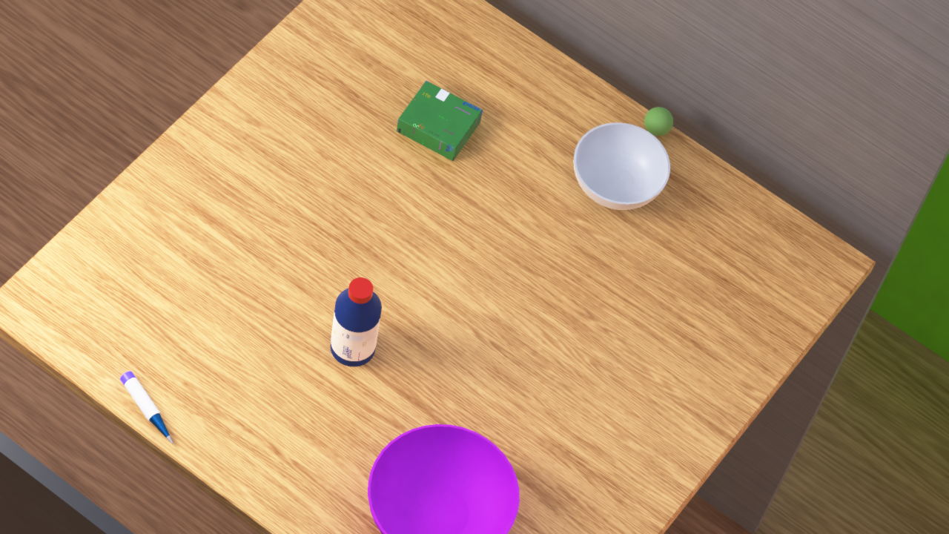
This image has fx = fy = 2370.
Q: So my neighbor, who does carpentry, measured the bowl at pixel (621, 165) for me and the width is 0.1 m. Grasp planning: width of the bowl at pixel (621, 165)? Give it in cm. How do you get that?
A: Real size = 10.0 cm (your figure)
So the width is 10.0 cm.
